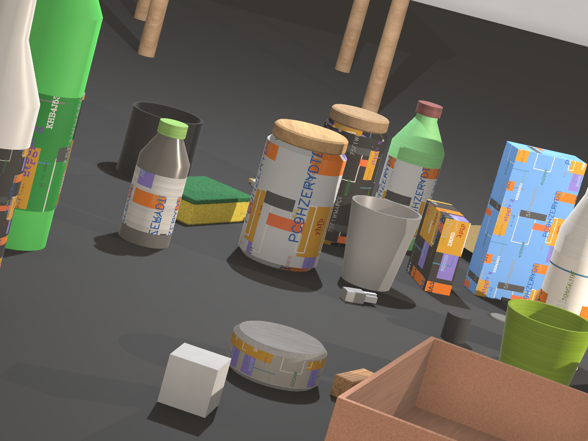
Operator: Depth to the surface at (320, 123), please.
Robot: 3.01m
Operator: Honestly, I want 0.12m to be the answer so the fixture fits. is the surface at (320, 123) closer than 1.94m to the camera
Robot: no
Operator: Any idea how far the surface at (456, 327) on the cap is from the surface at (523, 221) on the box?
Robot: 0.26m
